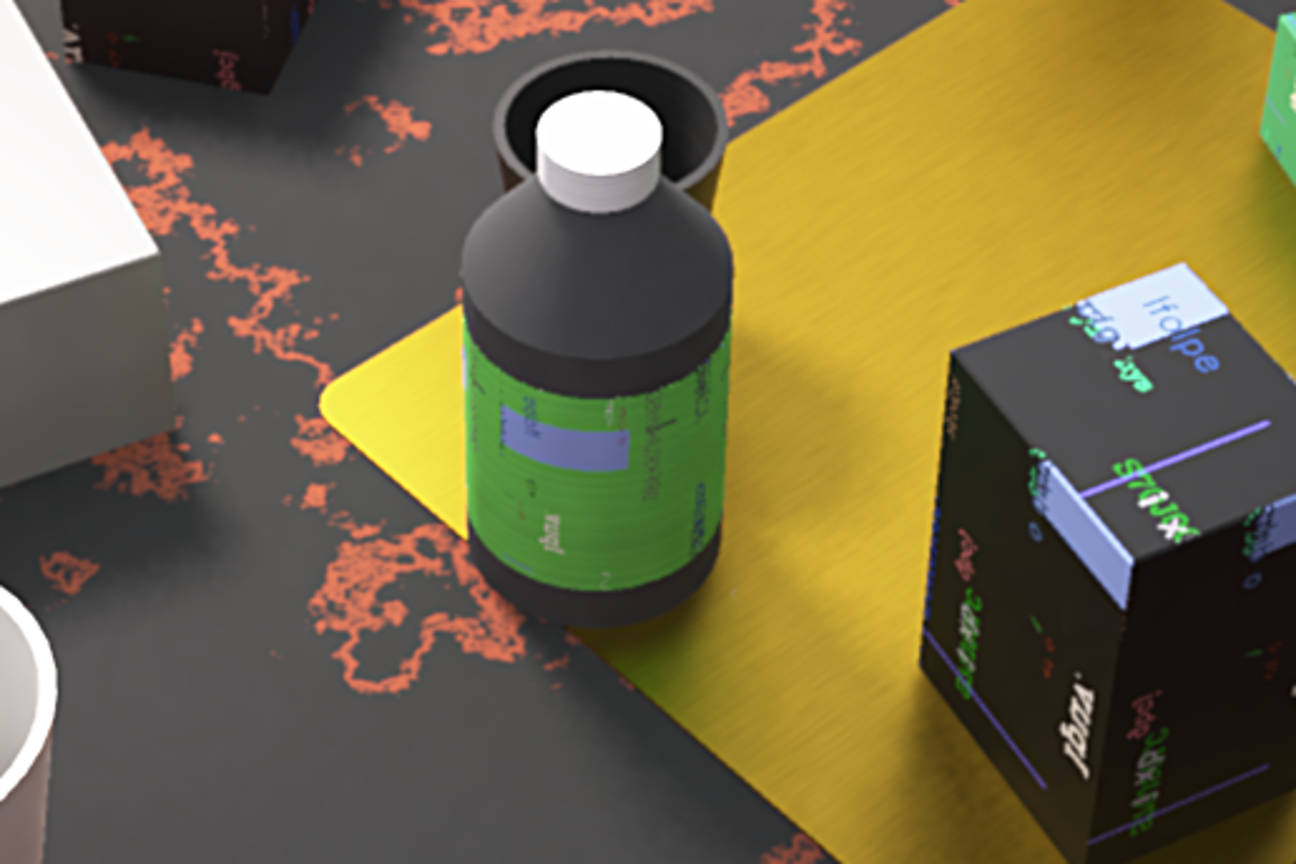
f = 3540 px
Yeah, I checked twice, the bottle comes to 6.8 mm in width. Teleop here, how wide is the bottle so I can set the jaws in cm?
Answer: It looks closer to 6.8 cm, so I'd double-check that 6.8 mm.
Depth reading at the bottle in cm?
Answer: 88.2 cm
